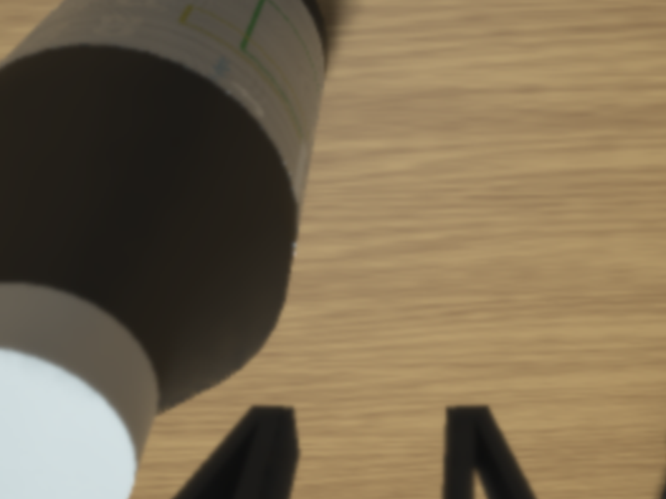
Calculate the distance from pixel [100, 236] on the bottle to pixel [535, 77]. 0.145 metres
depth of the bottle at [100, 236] 0.132 metres
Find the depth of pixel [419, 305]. 0.281 metres
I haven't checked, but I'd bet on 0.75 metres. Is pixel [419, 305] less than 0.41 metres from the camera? yes
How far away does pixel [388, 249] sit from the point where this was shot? 0.273 metres
